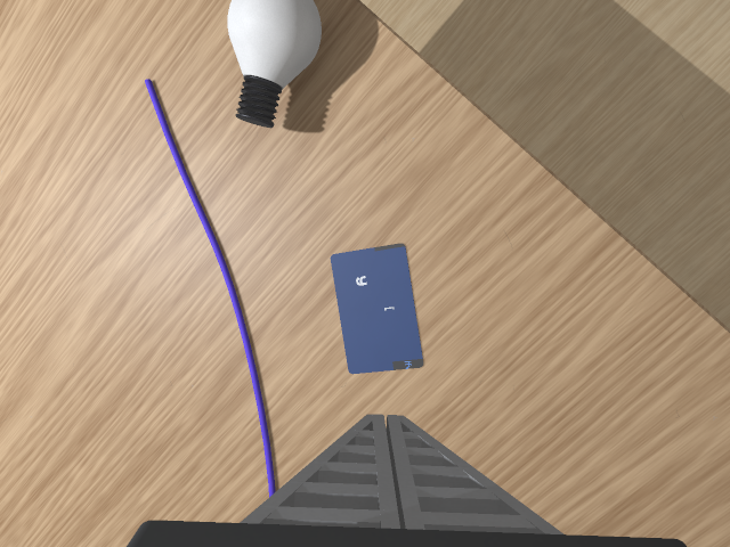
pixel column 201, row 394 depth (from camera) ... 364 mm
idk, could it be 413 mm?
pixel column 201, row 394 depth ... 364 mm
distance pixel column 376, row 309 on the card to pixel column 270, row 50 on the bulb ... 177 mm
